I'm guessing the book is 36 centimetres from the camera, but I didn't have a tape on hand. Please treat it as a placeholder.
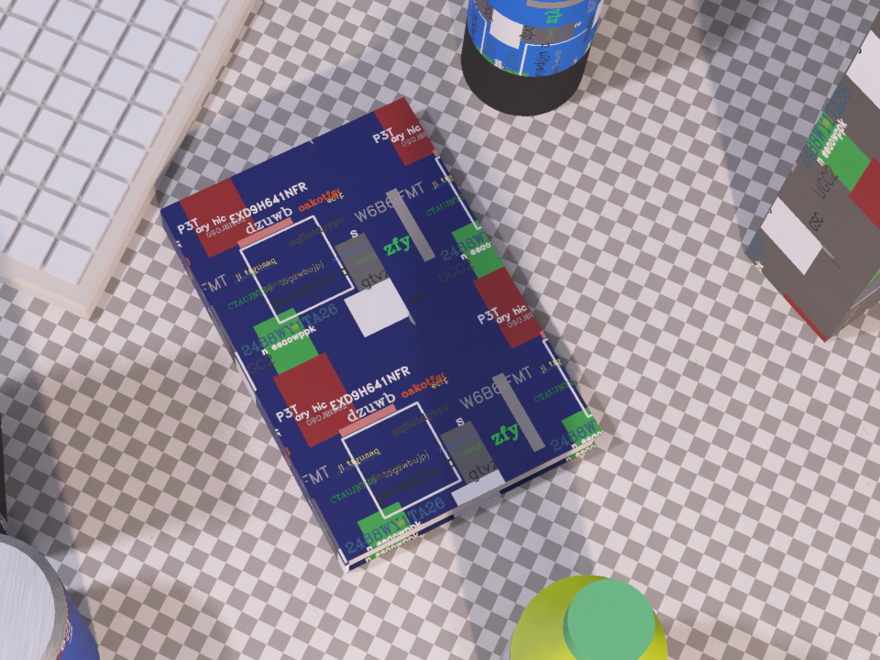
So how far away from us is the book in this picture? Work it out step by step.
Real span ≈ 12.9 cm
Endpoints: (251, 394), (502, 263)
Span in pixels = √((502 - 251)² + (394 - 263)²) = 283 px
Focal length ≈ 1850 px
Distance from the camera = focal length × real span / span in pixels = 1850 × 12.9 / 283 = 84.3 cm
